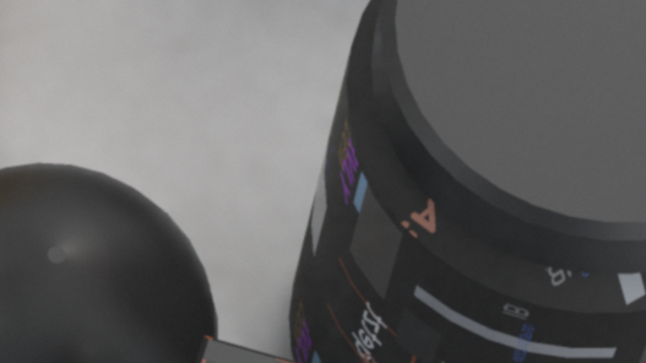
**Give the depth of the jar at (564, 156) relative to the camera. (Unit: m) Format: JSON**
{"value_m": 0.72}

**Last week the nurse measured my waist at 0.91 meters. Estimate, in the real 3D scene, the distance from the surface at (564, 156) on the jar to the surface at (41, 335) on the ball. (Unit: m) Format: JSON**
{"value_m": 0.09}

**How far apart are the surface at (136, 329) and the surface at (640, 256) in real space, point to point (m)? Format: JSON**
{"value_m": 0.09}

